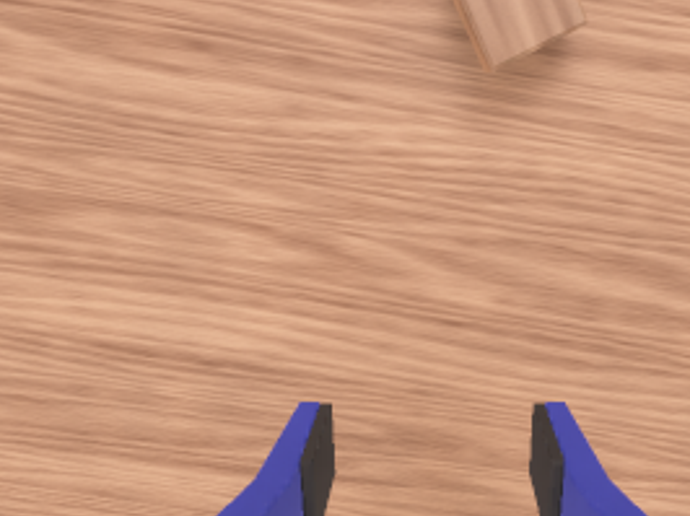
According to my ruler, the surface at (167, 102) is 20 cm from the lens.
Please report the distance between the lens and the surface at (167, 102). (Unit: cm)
20 cm.
